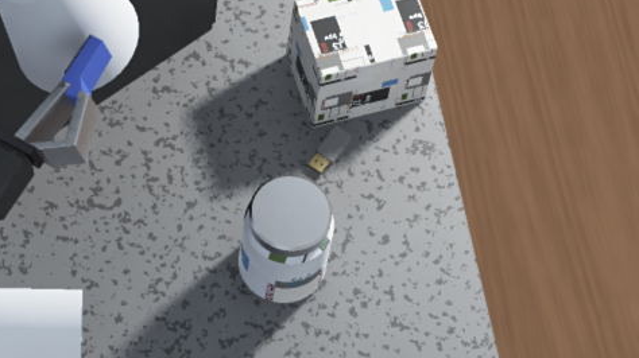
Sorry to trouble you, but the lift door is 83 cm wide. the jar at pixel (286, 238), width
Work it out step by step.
Depth ~ 207.9 cm
Opposite edges: (243, 231), (329, 246)
Apparent size = sqrt((329 - 243)**2 + (246 - 231)**2) = 87 px
Focal length ~ 2840 px
Actual size = depth * apparent size / focal length = 207.9 * 87 / 2840 = 6.4 cm
